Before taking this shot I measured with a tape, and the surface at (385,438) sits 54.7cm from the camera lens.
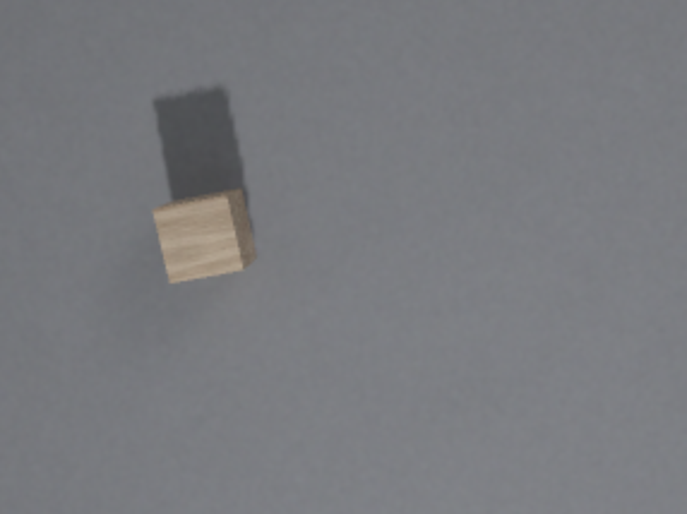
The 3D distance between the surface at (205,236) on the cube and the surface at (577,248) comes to 17.8cm.
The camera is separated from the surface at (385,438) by 54.7cm.
